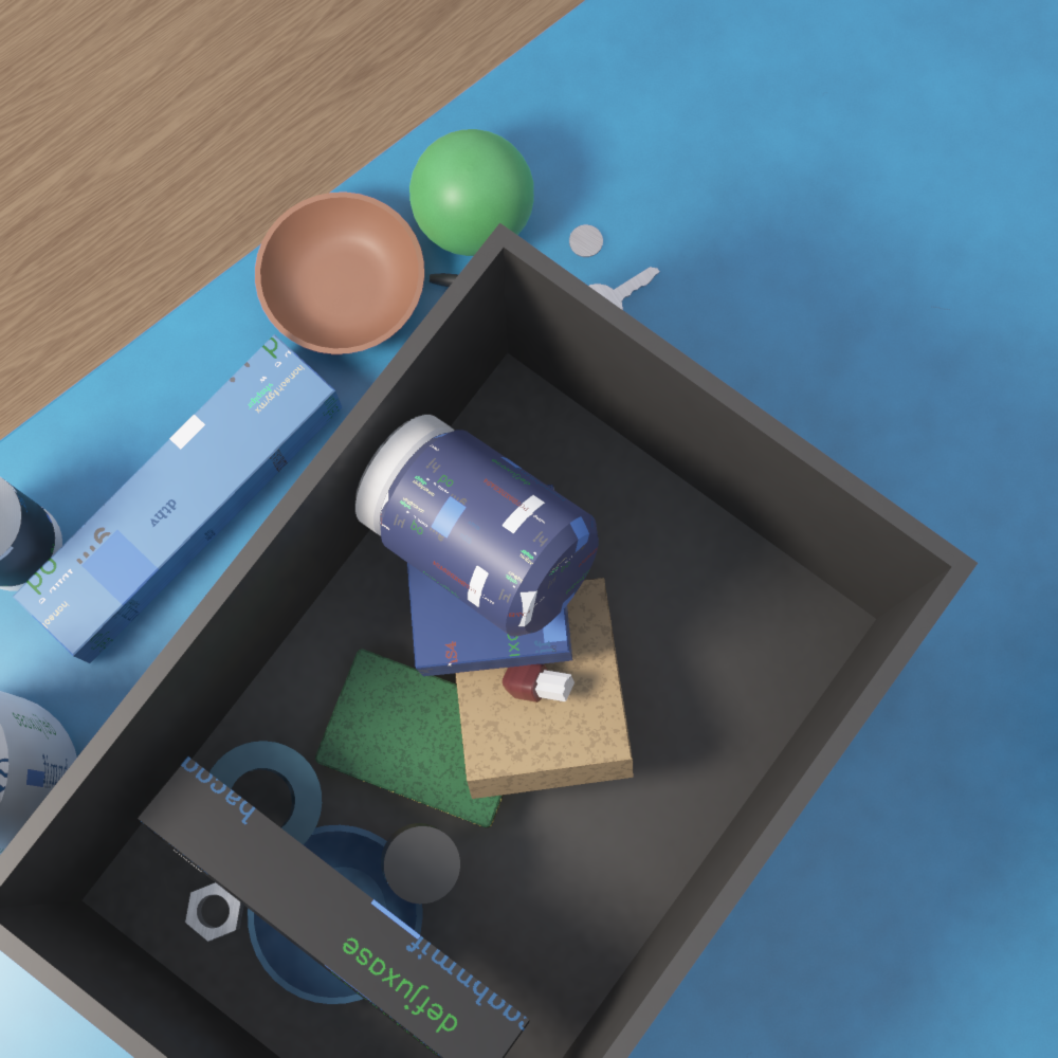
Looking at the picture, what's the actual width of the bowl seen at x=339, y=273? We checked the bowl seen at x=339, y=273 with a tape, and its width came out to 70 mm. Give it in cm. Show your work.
True span = 7.0 cm, as given
There's nothing to calculate: the width is 7.0 cm.
